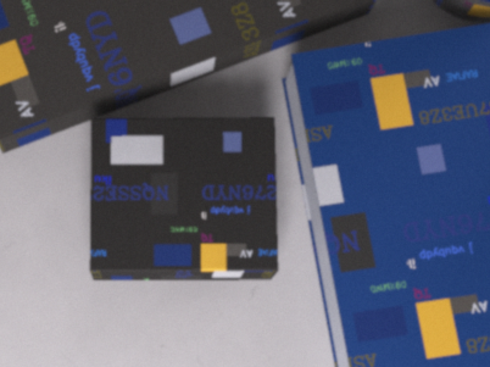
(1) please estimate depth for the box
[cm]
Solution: 42
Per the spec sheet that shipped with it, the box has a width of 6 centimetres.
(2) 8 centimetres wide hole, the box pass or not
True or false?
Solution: true
